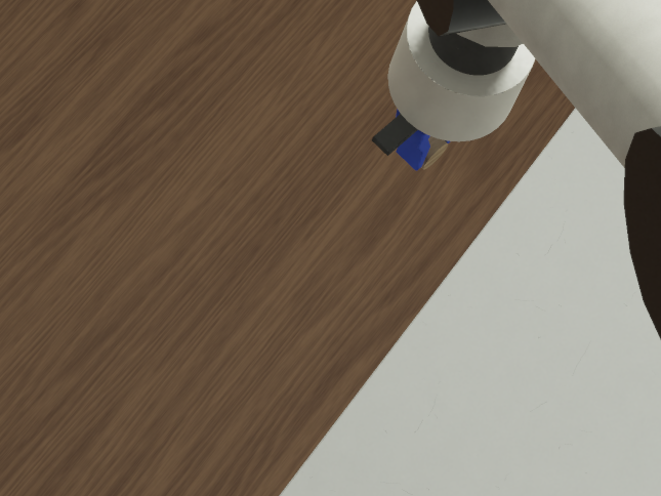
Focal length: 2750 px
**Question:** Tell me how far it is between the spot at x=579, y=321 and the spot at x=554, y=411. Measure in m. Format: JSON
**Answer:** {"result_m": 0.1}

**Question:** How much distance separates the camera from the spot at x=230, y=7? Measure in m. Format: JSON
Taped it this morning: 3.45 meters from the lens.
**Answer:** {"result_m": 3.45}

